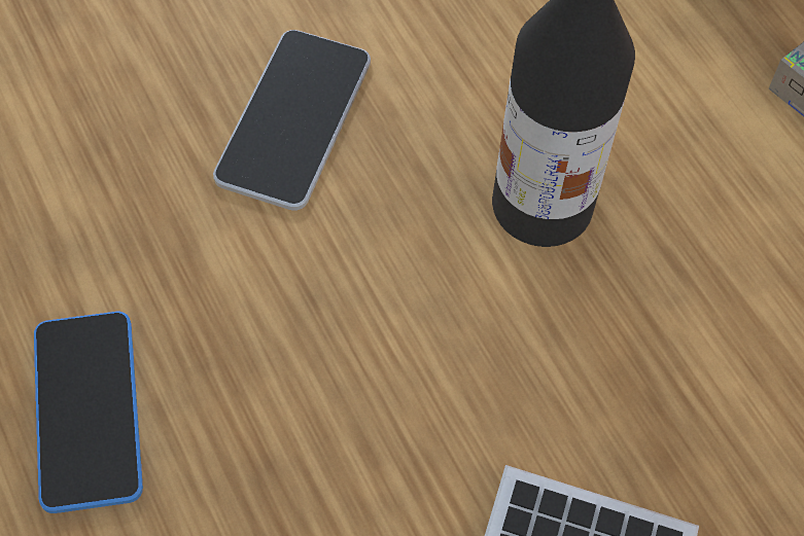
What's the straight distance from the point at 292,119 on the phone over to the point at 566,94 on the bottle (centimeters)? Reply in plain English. The straight-line distance between the point at 292,119 on the phone and the point at 566,94 on the bottle is 27.6 centimetres.
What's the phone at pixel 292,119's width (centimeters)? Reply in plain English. Width-wise, the phone at pixel 292,119 comes in at 7.5 centimetres.
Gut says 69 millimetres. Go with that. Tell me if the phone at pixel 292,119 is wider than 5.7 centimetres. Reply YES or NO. YES
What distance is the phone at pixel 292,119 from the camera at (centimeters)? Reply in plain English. The camera is separated from the phone at pixel 292,119 by 108 centimetres.
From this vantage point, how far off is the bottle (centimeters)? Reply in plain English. The distance from the camera to the bottle is 86.9 centimetres.
